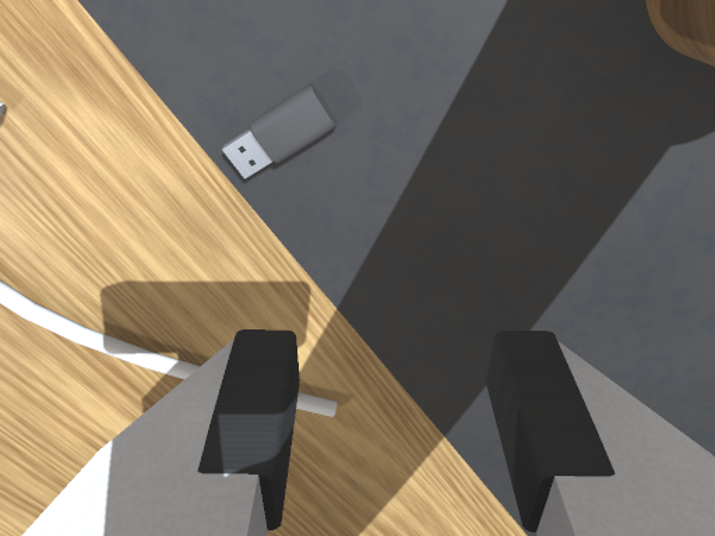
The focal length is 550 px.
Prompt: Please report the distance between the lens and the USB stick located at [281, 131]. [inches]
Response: The distance between the lens and the USB stick located at [281, 131] is 6.7 inches.

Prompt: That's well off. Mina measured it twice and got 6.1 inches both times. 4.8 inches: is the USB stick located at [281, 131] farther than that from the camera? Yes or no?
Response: yes

